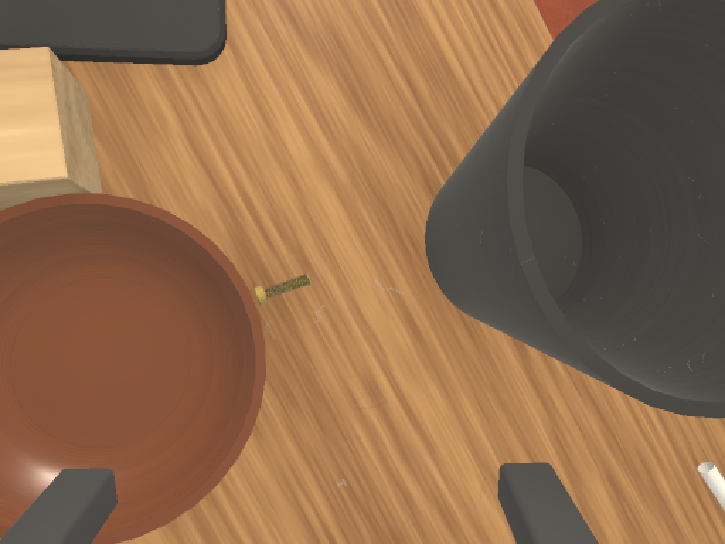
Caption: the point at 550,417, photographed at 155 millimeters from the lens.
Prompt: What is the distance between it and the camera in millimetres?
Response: 155

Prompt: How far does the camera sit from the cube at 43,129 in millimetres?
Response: 110

